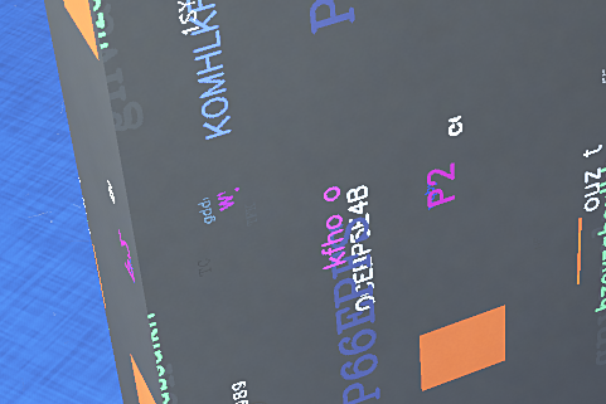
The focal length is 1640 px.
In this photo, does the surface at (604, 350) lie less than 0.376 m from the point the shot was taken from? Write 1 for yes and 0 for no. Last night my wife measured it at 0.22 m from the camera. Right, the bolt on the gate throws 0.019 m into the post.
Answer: 1
